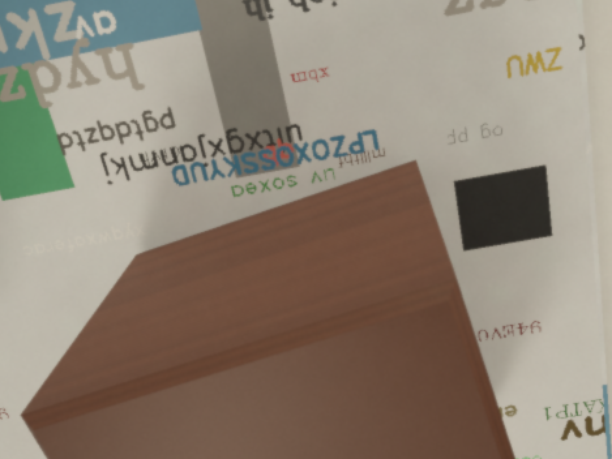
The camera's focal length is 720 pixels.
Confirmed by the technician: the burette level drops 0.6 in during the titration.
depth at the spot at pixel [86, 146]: 3.8 in.
